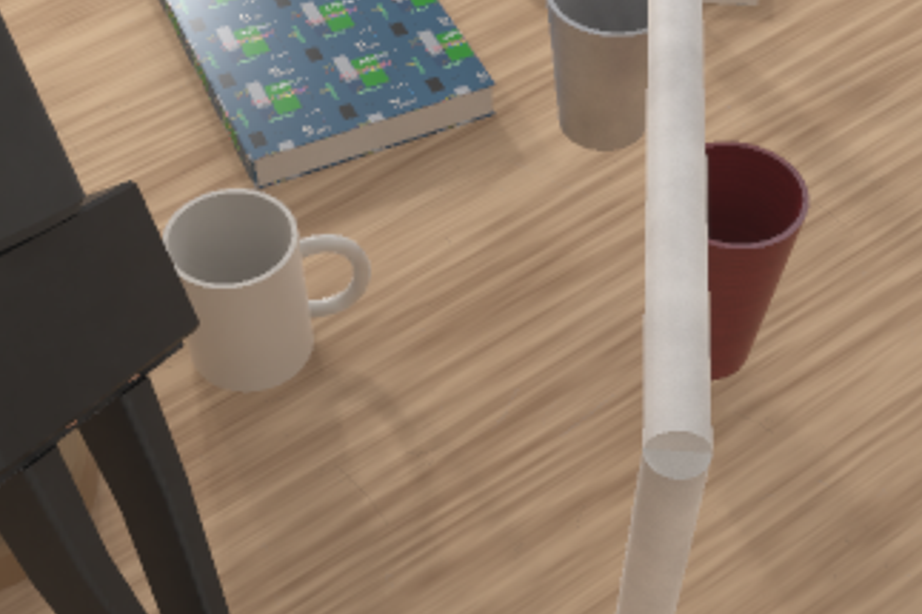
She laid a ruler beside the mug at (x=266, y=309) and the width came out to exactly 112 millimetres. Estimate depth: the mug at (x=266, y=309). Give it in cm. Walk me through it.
Actual size ≈ 11.2 cm (as stated)
Edges: (172, 221), (312, 338)
Size in the image = √((312 - 172)² + (338 - 221)²) = 182 px
Focal length ≈ 1430 px
Depth = focal length · actual size / size in the image = 1430 · 11.2 / 182 = 88.0 cm
